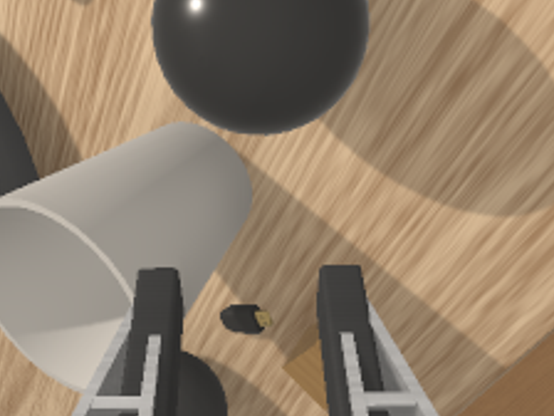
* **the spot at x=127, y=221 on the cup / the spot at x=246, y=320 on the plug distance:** 122 millimeters
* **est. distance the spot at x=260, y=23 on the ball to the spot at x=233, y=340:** 210 millimeters
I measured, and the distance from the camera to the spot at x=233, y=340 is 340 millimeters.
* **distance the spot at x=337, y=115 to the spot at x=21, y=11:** 163 millimeters
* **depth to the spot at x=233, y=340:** 340 millimeters
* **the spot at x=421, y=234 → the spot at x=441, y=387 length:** 78 millimeters
